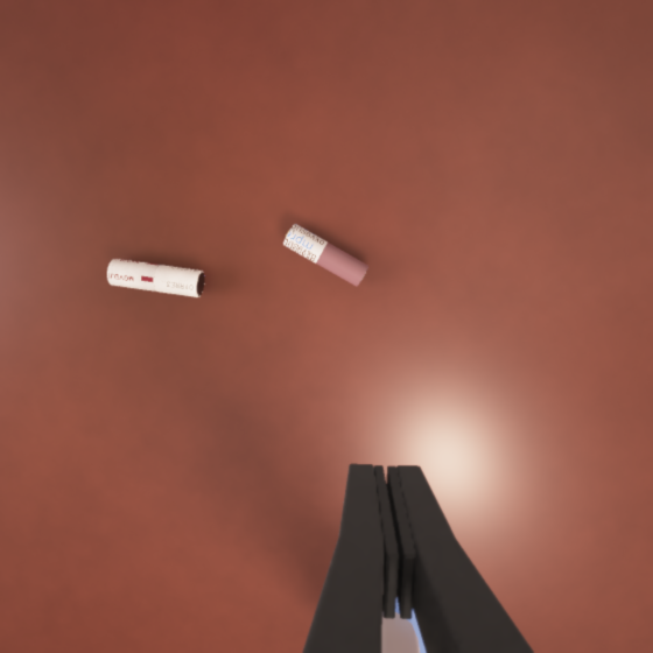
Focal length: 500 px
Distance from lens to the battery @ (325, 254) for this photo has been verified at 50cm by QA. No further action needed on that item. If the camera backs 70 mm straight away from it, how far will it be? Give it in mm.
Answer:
570 mm
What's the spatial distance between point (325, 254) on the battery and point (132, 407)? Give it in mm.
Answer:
Approx. 286 mm
